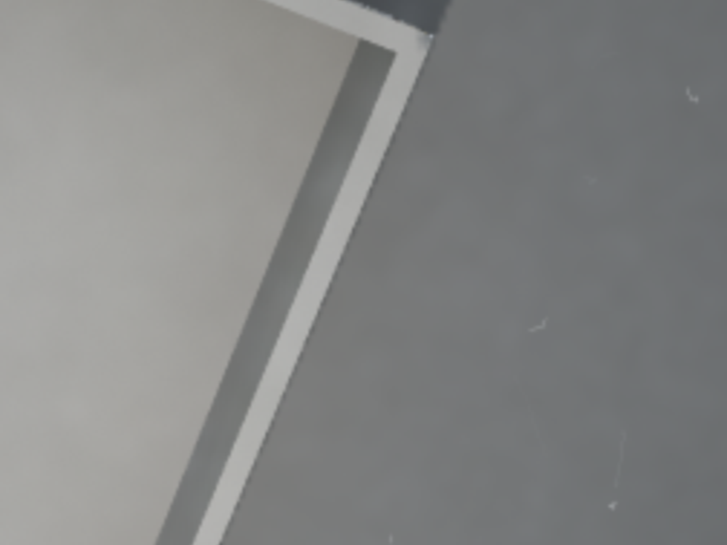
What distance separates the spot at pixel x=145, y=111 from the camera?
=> 25.5 centimeters
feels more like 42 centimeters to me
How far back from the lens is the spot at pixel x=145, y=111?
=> 25.5 centimeters
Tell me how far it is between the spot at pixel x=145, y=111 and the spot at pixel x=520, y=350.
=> 11.8 centimeters
